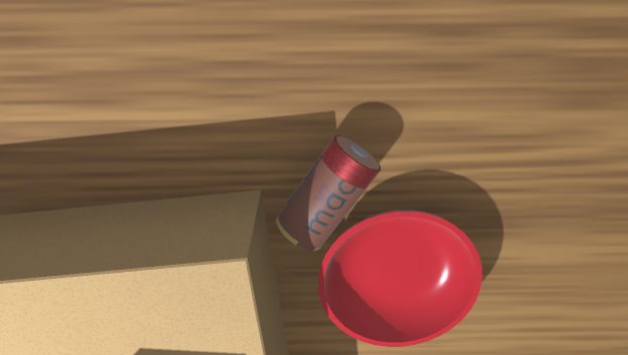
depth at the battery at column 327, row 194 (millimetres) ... 234
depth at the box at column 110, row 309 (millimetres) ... 216
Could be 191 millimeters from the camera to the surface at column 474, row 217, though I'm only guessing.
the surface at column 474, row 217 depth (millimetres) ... 268
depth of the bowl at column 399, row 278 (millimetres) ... 279
